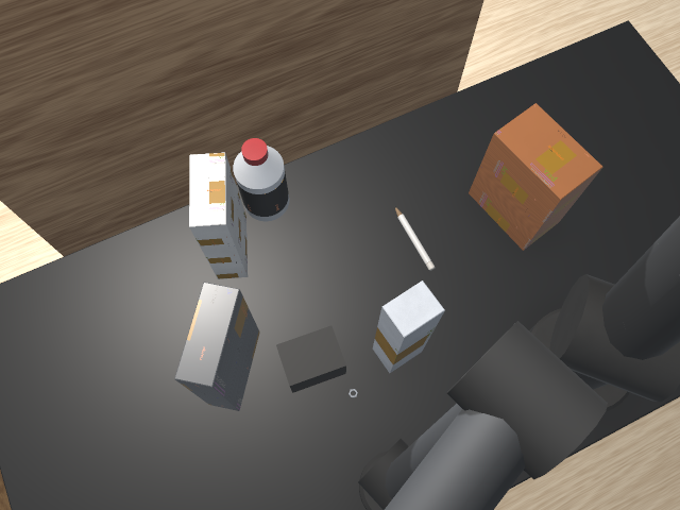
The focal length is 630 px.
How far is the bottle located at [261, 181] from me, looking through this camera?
29.8 inches
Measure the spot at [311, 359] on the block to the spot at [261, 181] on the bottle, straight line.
8.7 inches
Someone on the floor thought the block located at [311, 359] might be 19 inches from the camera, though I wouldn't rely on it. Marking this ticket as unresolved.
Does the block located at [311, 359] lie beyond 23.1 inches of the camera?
yes
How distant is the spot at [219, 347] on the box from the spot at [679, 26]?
68.4 inches
